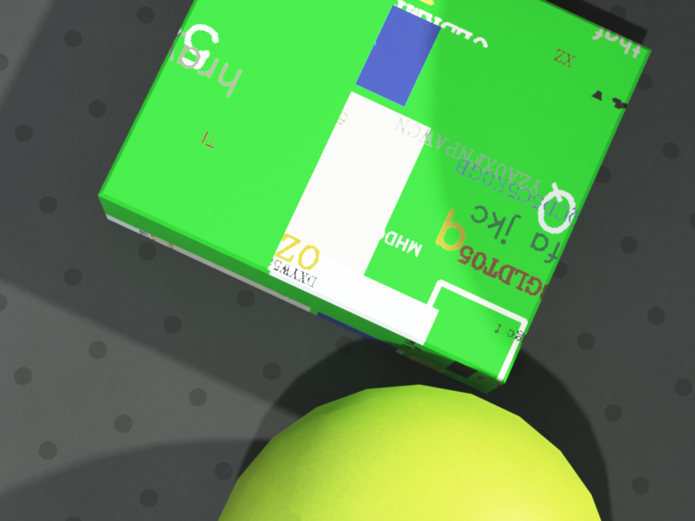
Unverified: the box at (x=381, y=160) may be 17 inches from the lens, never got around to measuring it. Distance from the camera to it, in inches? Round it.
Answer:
14
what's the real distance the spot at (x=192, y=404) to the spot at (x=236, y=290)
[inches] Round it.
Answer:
1
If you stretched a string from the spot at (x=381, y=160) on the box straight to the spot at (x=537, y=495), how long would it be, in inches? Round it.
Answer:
3
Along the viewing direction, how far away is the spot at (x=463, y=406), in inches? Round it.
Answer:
13
